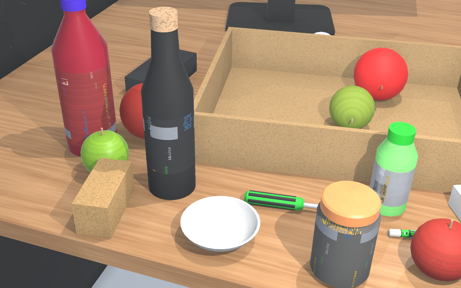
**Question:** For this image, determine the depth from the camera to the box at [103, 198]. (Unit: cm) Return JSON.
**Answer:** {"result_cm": 63.4}

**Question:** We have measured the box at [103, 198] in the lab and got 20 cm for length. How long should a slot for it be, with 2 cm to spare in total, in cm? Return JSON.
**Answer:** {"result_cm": 22}

